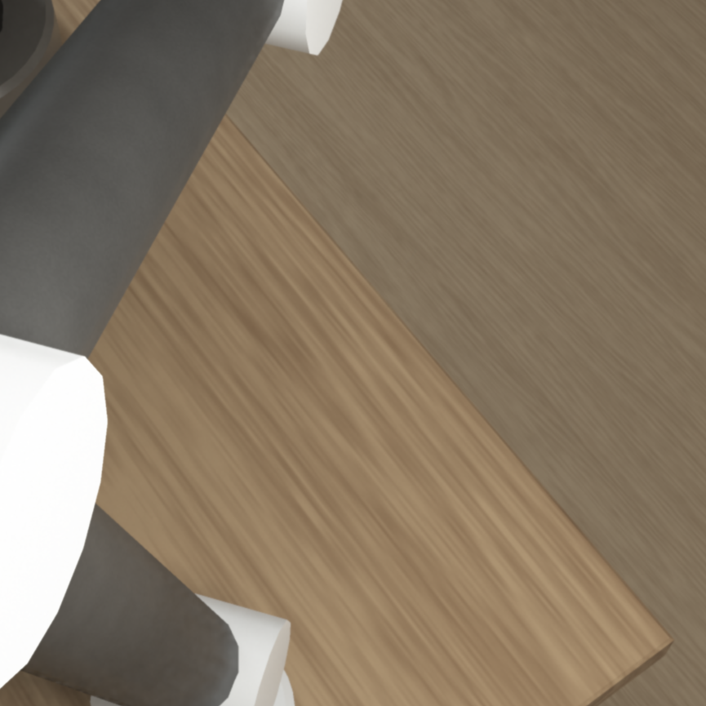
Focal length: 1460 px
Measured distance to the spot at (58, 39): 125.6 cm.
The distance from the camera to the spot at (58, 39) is 125.6 cm.
